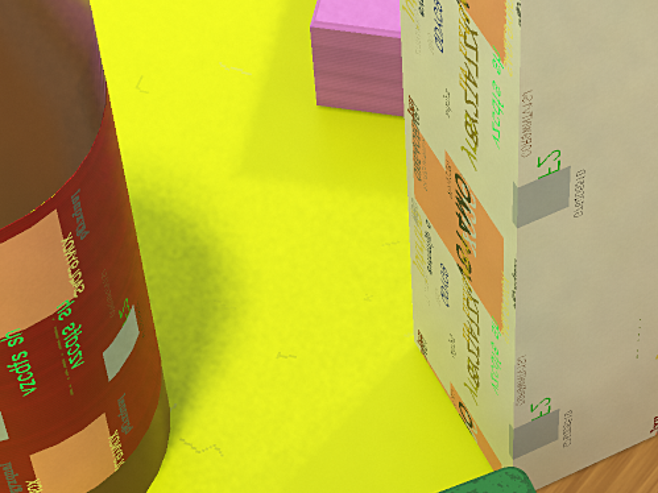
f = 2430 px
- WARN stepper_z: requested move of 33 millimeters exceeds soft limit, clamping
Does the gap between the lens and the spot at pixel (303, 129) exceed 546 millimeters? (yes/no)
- no
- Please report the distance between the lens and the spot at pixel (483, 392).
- 406 millimeters
